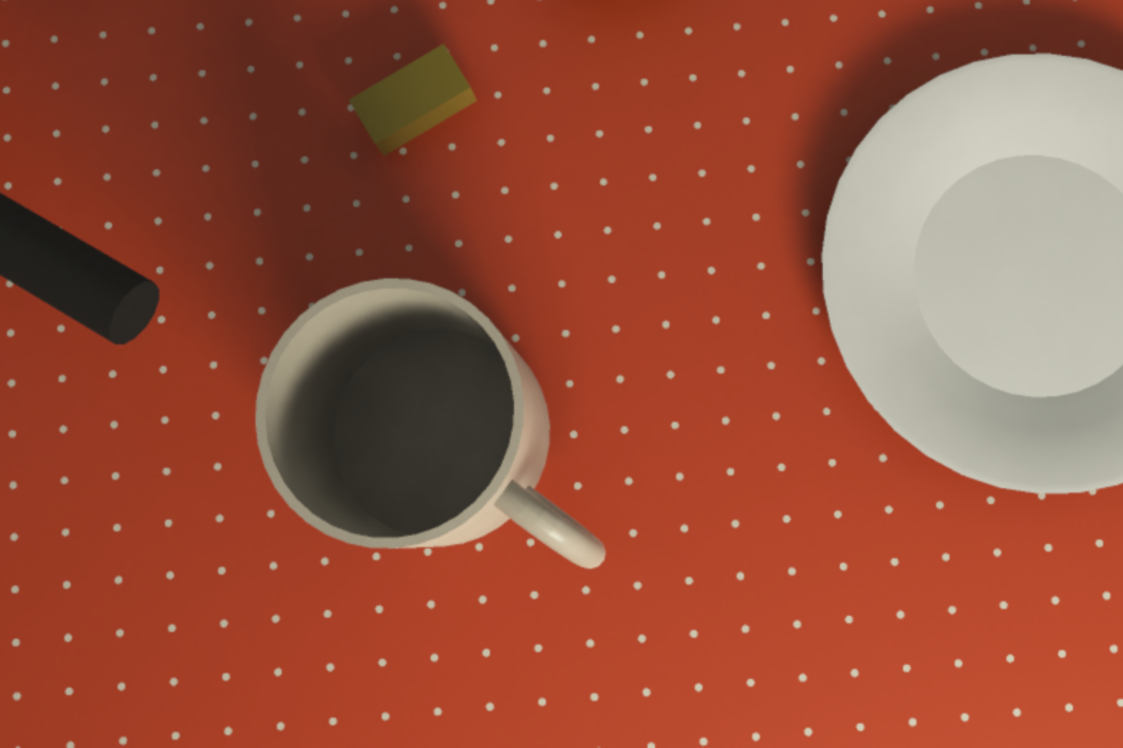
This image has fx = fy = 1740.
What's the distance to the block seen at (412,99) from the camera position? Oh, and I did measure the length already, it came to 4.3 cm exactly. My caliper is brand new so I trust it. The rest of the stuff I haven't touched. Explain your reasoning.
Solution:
Actual span: about 4.3 cm (as stated)
Edges: (366, 127), (460, 71)
Span in the image = sqrt((460 - 366)^2 + (127 - 71)^2) = 109 px
Depth = focal length * actual span / span in the image = 1740 * 4.3 / 109 = 68.6 cm
